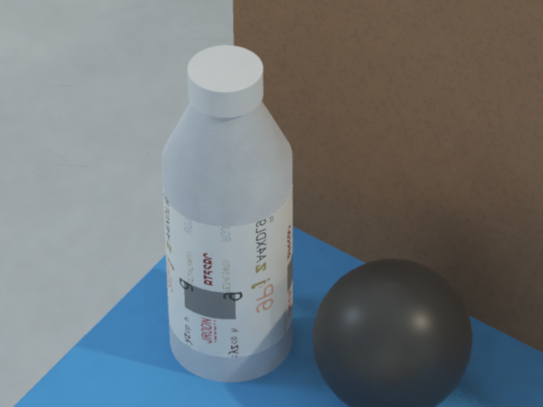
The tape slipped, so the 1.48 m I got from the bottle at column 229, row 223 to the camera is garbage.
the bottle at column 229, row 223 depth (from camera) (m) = 1.03
